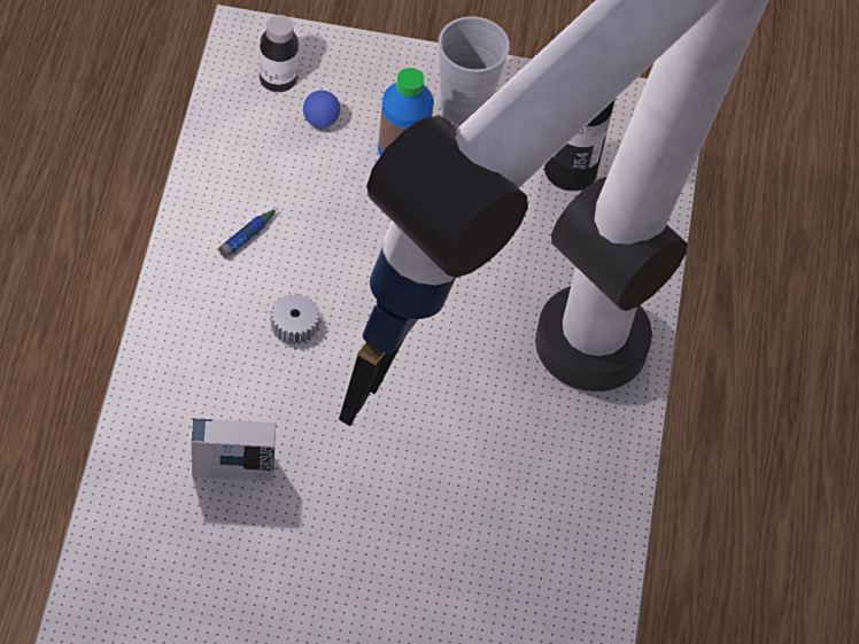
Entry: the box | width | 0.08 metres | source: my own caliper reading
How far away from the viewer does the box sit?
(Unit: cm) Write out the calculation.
Physical size = 8.0 cm, as given
Opposite edges: (192, 447), (273, 451)
Size in pixels = √((273 - 192)² + (451 - 447)²) = 81 px
Focal length ≈ 2150 px
Depth = focal length × physical size / size in pixels = 2150 × 8.0 / 81 = 212.3 cm
